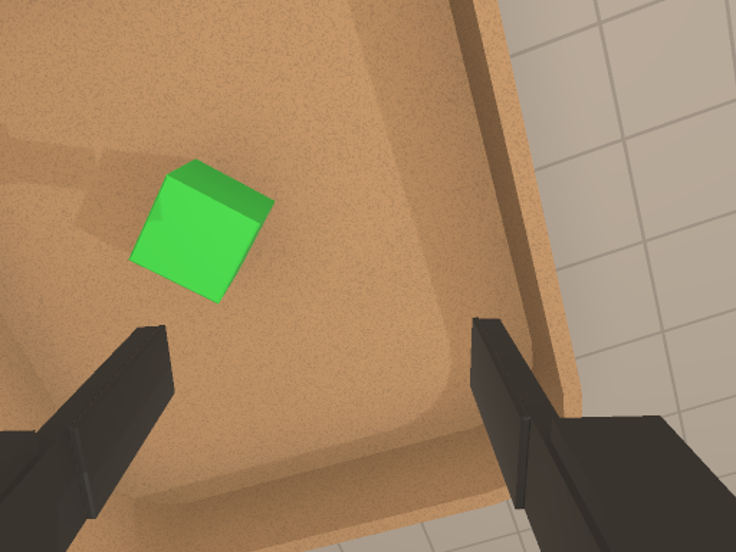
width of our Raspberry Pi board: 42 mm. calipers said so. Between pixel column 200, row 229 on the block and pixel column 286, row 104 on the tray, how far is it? 64 mm
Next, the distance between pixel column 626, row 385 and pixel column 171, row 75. 259 mm
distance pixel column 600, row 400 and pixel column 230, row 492 200 mm
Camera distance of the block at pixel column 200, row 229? 202 mm
